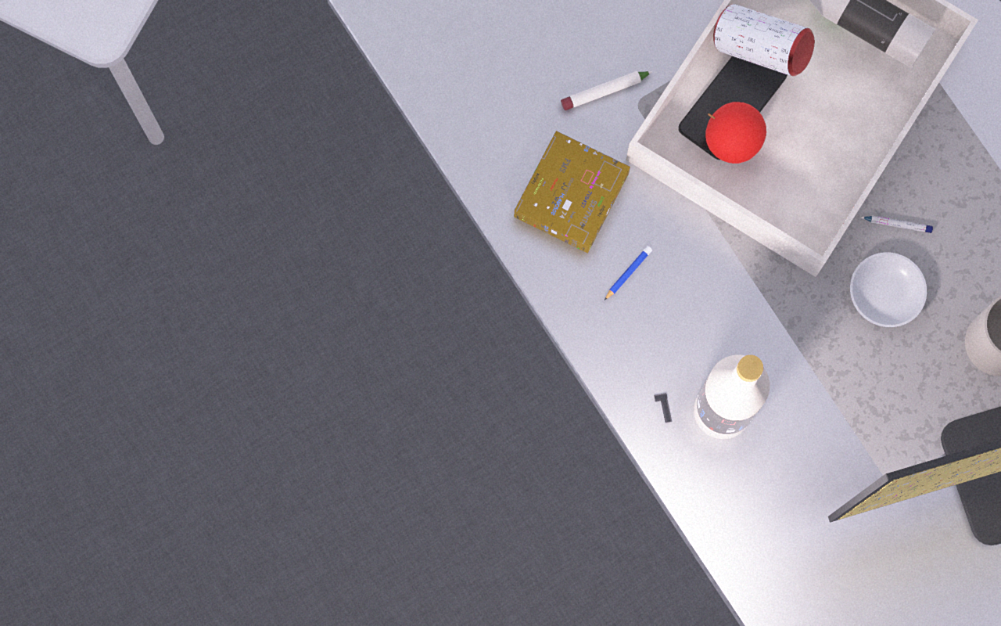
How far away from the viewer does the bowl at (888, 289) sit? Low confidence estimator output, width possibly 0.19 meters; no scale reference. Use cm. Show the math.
Physical size ≈ 10.0 cm
Edges: (850, 289), (926, 289)
Size in the image = 926 − 850 = 76 px
Focal length ≈ 2030 px
Distance from the camera = focal length × physical size / size in the image = 2030 × 10.0 / 76 = 267.1 cm
